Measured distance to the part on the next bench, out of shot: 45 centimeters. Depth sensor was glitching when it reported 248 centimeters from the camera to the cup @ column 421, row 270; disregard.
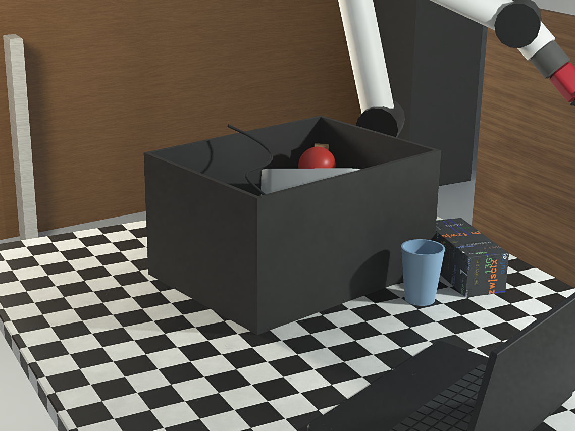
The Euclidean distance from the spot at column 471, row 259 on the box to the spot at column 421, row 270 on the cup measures 10 centimeters.
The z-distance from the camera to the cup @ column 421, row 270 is 162 centimeters.
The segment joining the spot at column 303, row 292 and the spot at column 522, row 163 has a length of 85 centimeters.
